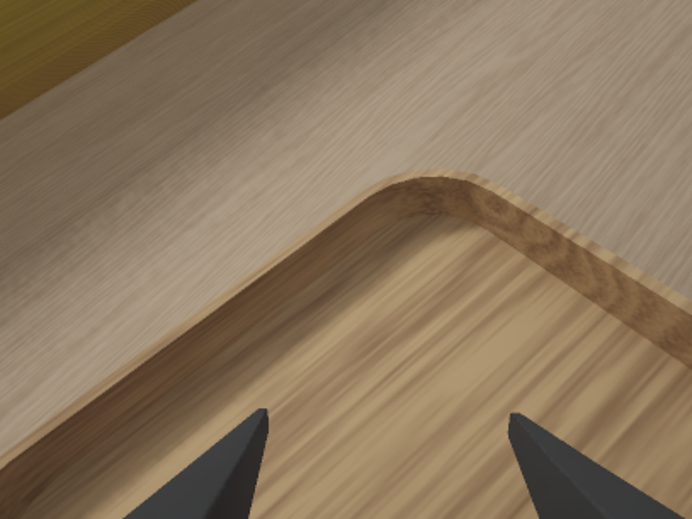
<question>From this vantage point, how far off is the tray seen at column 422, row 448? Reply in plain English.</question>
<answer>The scene depth at the tray seen at column 422, row 448 is 184 mm.</answer>
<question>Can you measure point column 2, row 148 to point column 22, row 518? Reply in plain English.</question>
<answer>The Euclidean distance from point column 2, row 148 to point column 22, row 518 measures 306 mm.</answer>
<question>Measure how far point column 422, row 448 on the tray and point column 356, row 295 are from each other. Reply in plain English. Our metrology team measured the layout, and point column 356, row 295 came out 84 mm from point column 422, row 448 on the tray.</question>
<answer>Point column 422, row 448 on the tray and point column 356, row 295 are 84 mm apart.</answer>
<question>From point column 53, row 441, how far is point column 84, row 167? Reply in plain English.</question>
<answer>The distance from point column 53, row 441 to point column 84, row 167 is 233 mm.</answer>
